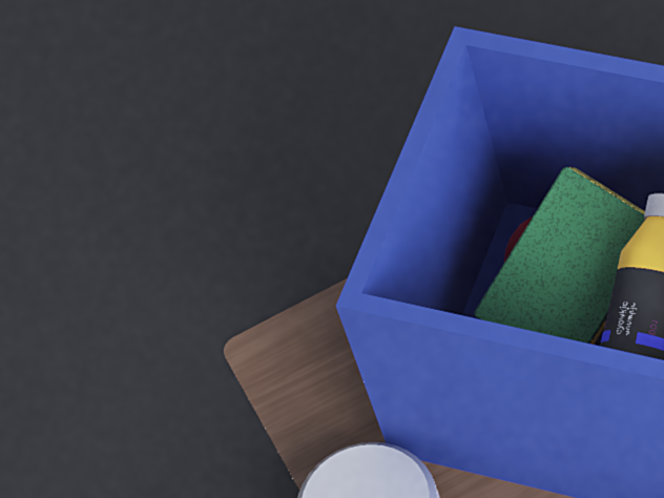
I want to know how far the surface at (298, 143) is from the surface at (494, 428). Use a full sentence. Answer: Measured point to point, the surface at (298, 143) and the surface at (494, 428) are 31 centimeters apart.
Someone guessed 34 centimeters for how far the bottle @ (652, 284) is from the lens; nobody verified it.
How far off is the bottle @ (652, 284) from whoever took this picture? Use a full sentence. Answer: The camera sees the bottle @ (652, 284) at a depth of 174 centimeters.
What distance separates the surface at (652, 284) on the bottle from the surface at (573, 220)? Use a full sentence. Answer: A straight line from the surface at (652, 284) on the bottle to the surface at (573, 220) would be 8 centimeters long.
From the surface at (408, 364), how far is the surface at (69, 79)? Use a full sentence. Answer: From the surface at (408, 364) to the surface at (69, 79) it is 43 centimeters.
